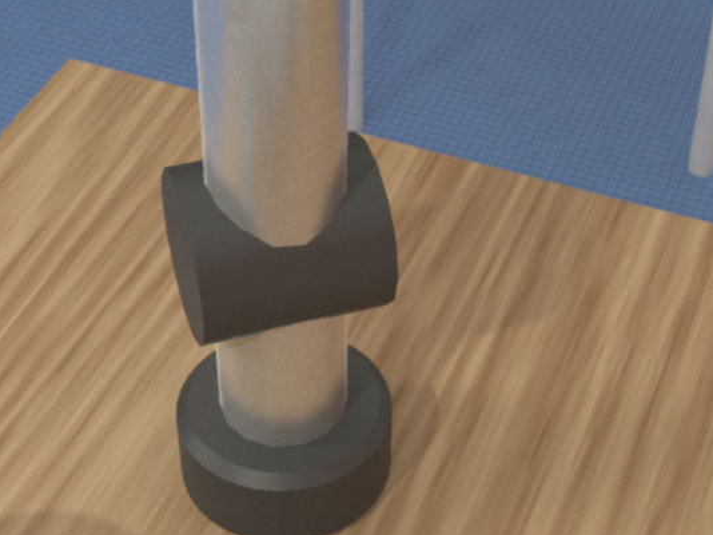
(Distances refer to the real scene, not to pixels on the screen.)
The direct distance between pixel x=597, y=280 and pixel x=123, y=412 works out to 0.191 m.
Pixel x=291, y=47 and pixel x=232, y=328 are 0.101 m apart.
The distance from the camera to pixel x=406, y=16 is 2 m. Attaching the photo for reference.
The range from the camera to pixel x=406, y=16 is 2 m.
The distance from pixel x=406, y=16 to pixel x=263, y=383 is 1.503 m.
